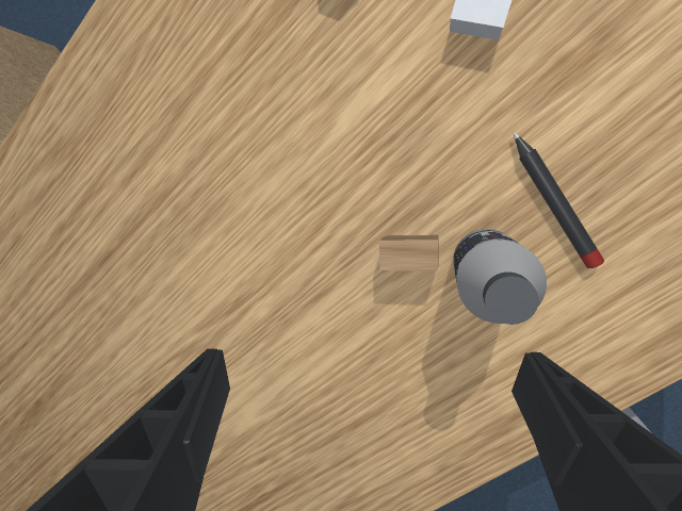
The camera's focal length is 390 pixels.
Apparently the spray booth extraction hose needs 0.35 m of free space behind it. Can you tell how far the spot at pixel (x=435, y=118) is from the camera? 0.36 m.
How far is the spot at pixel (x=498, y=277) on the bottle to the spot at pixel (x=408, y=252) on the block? 0.117 m.
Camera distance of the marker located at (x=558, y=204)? 0.333 m.
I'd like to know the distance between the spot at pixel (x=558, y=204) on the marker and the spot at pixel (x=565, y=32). 0.144 m.
